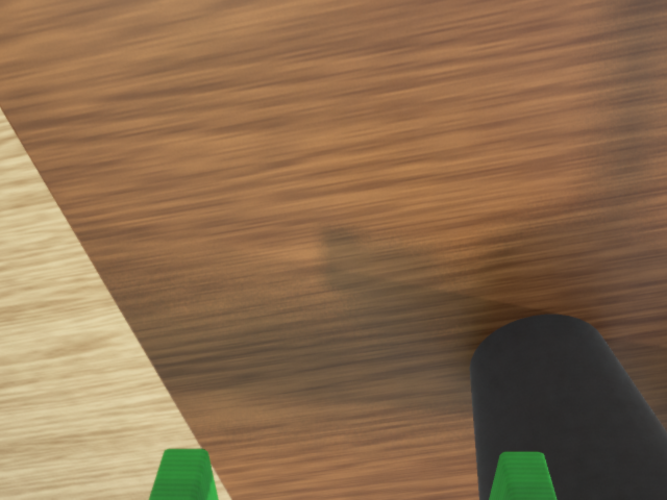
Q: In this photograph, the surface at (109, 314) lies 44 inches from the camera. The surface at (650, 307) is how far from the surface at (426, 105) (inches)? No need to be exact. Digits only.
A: 4
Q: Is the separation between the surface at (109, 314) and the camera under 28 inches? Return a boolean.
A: false
